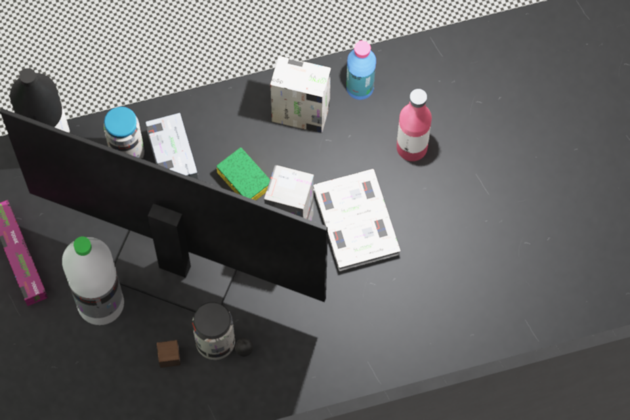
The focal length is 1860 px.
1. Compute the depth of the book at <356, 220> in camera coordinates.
11.7 ft
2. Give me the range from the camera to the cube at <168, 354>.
11.3 ft
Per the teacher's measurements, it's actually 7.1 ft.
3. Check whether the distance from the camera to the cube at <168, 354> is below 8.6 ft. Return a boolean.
True
